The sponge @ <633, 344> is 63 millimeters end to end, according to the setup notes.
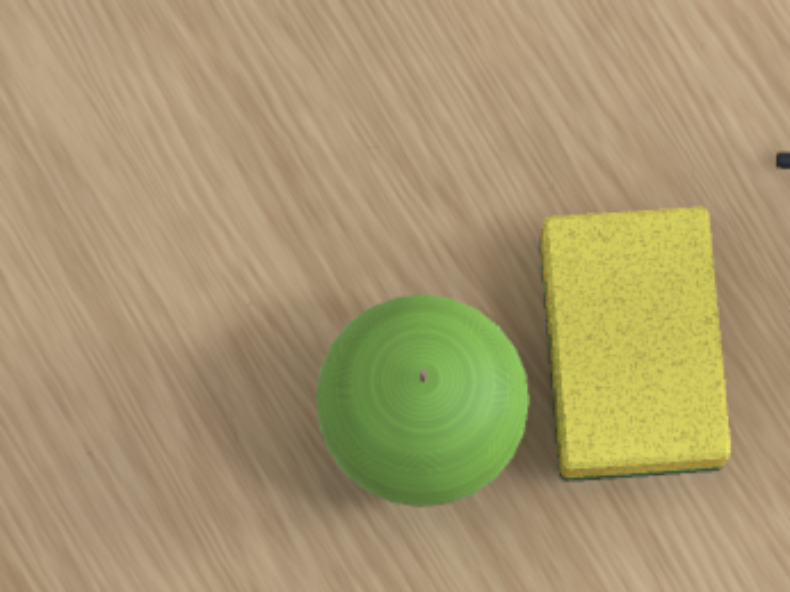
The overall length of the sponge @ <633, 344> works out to 63 millimeters.
